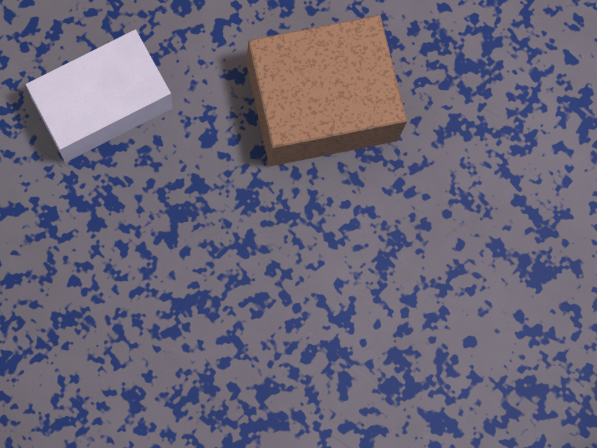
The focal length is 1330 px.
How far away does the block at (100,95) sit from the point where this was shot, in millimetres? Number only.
648
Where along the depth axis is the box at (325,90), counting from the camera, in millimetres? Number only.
637
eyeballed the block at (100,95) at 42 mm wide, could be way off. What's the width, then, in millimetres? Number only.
43
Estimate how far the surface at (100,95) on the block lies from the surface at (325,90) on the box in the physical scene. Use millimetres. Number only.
110
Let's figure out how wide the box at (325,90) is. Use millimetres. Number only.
69
